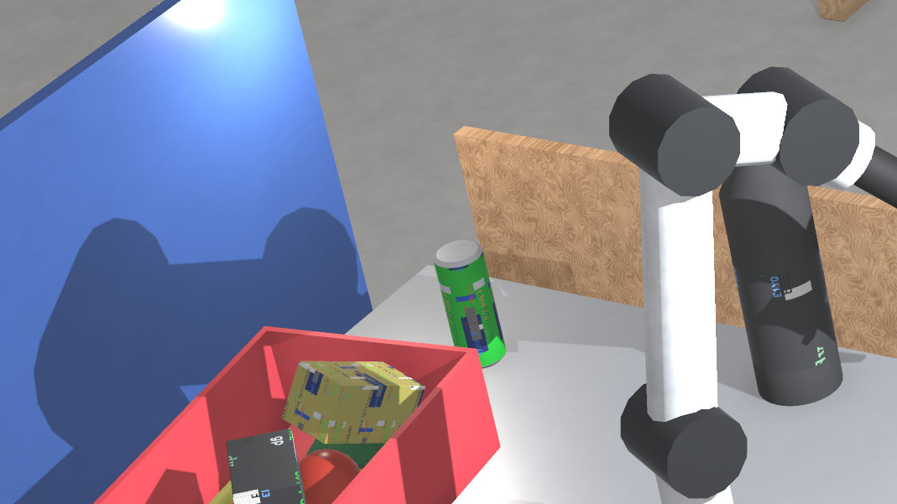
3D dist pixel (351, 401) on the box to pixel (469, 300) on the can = 26 cm.
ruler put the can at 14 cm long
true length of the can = 14 cm.
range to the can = 435 cm.
